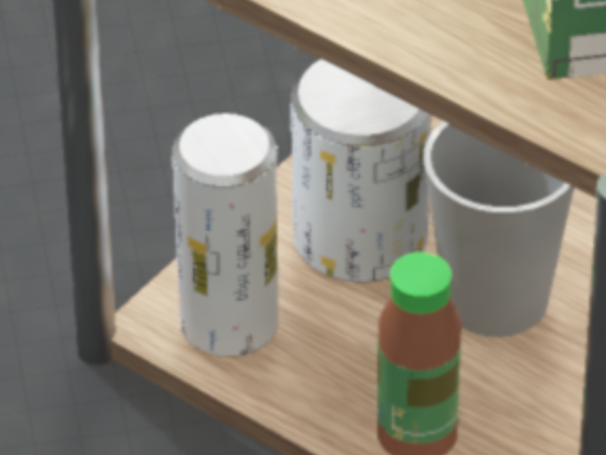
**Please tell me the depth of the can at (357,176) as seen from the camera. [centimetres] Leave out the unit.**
195

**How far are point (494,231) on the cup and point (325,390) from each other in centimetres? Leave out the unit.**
13

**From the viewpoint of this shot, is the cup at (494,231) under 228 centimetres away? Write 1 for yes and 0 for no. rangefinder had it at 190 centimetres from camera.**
1

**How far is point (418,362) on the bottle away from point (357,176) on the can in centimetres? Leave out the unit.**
13

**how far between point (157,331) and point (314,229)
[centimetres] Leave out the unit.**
10

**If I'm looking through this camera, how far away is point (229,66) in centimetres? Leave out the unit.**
215

